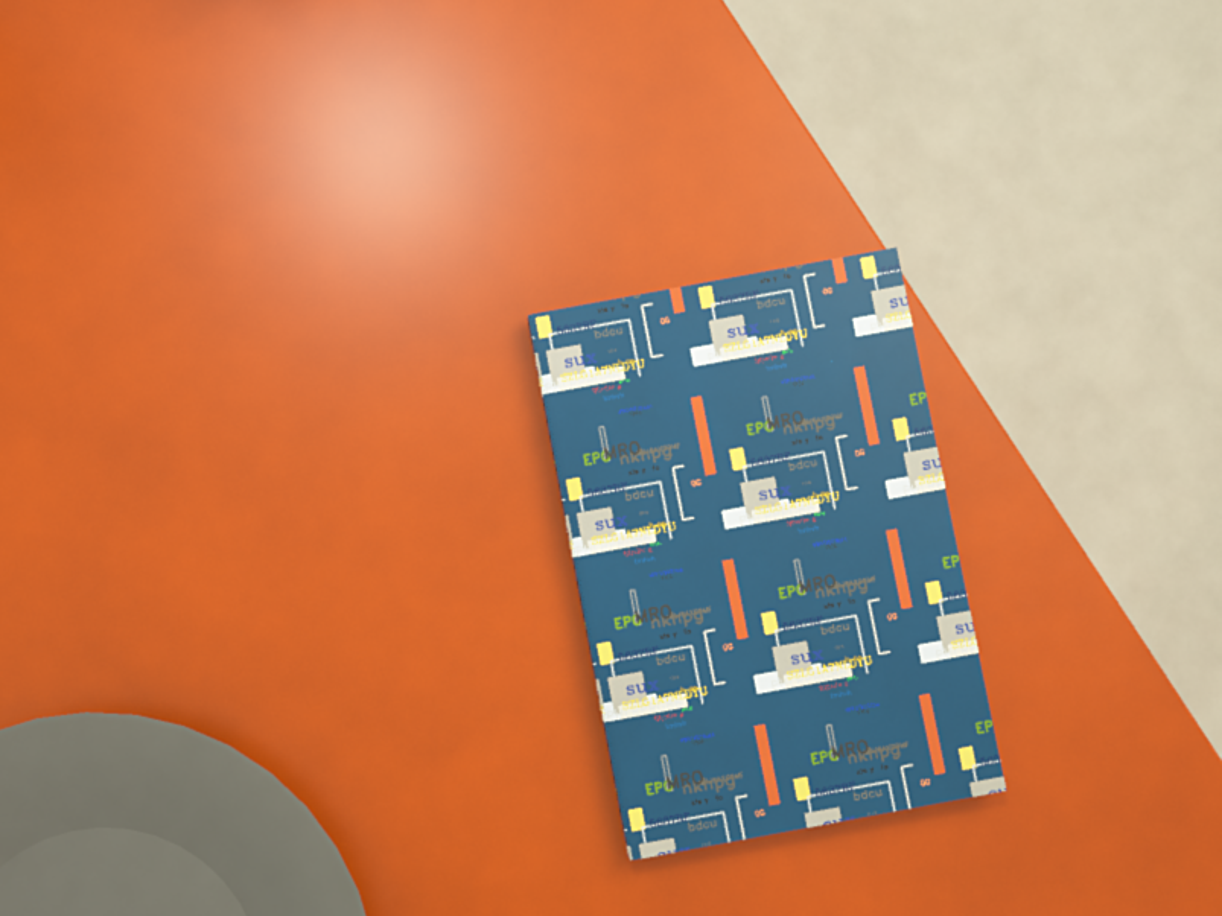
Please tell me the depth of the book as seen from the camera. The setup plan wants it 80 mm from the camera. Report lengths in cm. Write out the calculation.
True size ≈ 23.9 cm
Endpoints: (715, 281), (817, 825)
Apparent size = sqrt((817 - 715)^2 + (825 - 281)^2) = 553 px
Focal length ≈ 1340 px
Depth = focal length * true size / apparent size = 1340 * 23.9 / 553 = 57.9 cm
